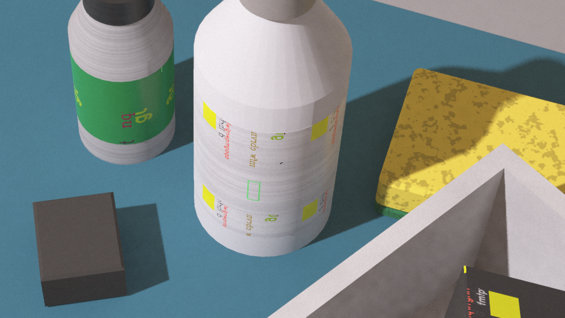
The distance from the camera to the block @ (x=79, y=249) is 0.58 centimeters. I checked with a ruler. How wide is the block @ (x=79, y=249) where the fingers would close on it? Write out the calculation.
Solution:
0.58 centimeters can't be right, so I'll go by the picture.
Depth ≈ 54.7 cm
Edges: (38, 254), (121, 243)
Size in pixels = √((121 - 38)² + (254 - 243)²) = 84 px
Focal length ≈ 1330 px
Actual size = depth × size in pixels / focal length = 54.7 × 84 / 1330 = 3.5 cm
